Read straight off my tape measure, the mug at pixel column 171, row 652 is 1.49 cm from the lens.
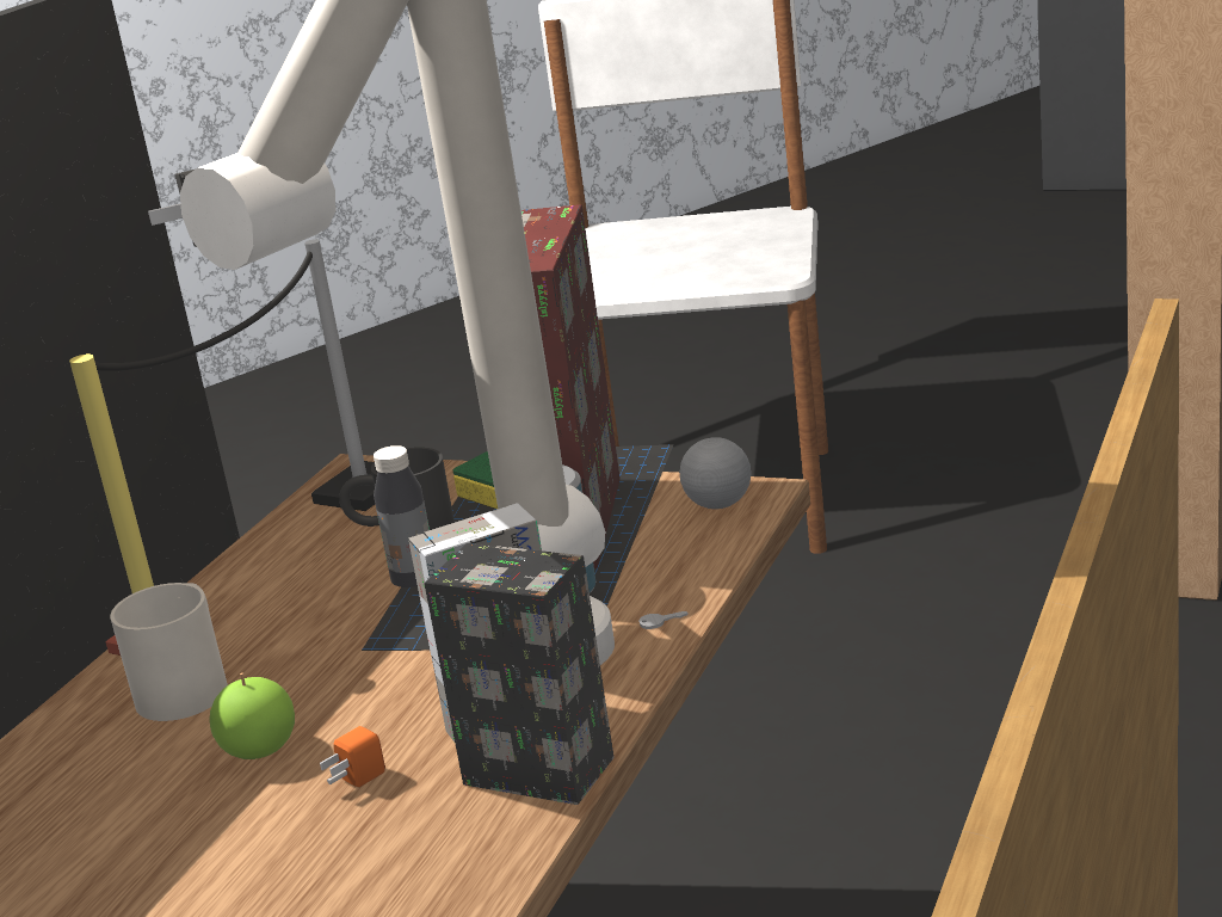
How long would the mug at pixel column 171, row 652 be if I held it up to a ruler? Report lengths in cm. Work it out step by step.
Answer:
1.49 cm can't be right, so I'll go by the picture.
Distance ≈ 149.0 cm
Endpoints: (153, 586), (185, 717)
Size in pixels = √((185 - 153)² + (717 - 586)²) = 135 px
Focal length ≈ 1790 px
Real size = distance · size in pixels / focal length = 149.0 · 135 / 1790 = 11.2 cm
